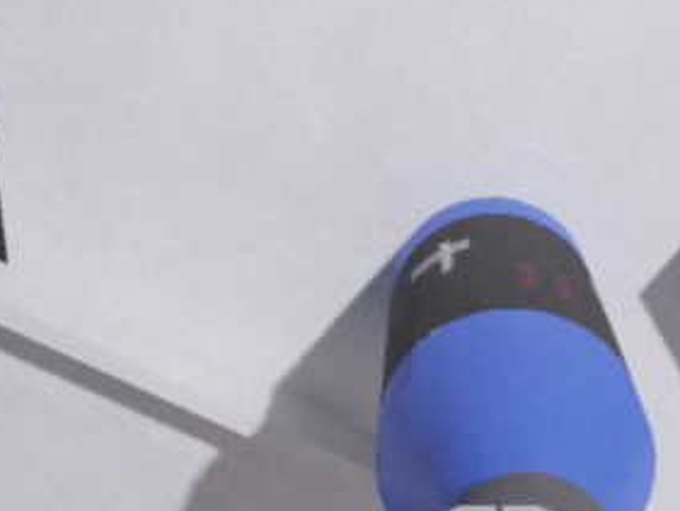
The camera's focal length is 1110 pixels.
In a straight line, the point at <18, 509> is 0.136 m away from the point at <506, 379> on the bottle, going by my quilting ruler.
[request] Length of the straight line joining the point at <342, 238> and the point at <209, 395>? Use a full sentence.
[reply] The straight-line distance between the point at <342, 238> and the point at <209, 395> is 0.039 m.
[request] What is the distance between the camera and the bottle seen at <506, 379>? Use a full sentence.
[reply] The z-distance from the camera to the bottle seen at <506, 379> is 0.146 m.
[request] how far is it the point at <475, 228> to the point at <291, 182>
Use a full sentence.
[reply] As the crow flies, the point at <475, 228> to the point at <291, 182> is 0.04 m.
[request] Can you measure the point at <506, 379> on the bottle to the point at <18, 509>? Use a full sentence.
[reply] The segment joining the point at <506, 379> on the bottle and the point at <18, 509> has a length of 0.136 m.
